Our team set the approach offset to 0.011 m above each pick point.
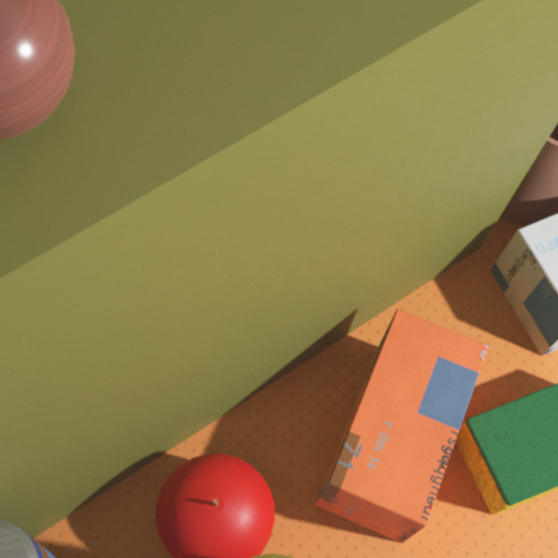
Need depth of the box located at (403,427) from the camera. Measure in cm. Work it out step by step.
Actual size ≈ 13.6 cm
Endpoints: (365, 526), (444, 328)
Size in pixels = sqrt((444 - 365)^2 + (526 - 328)^2) = 213 px
Focal length ≈ 950 px
Depth = focal length * actual size / size in pixels = 950 * 13.6 / 213 = 60.7 cm
